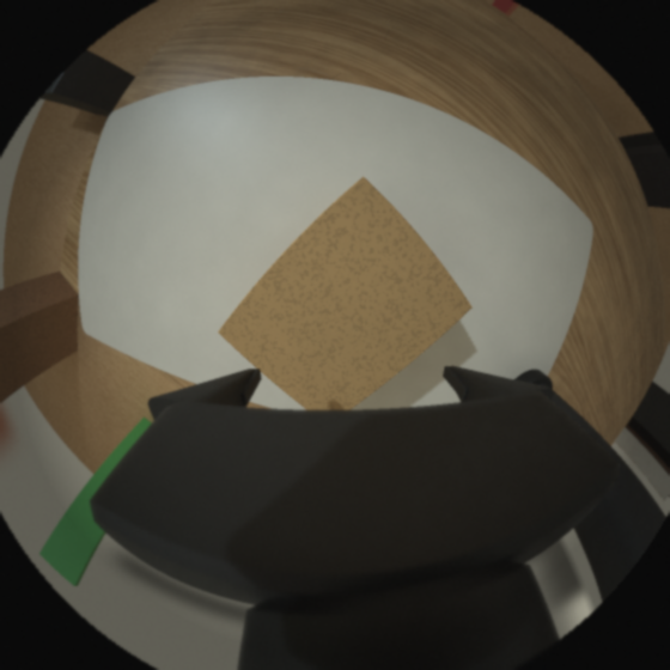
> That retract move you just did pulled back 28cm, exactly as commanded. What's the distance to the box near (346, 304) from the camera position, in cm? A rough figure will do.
14
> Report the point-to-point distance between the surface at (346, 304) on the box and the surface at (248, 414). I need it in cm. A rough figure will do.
11
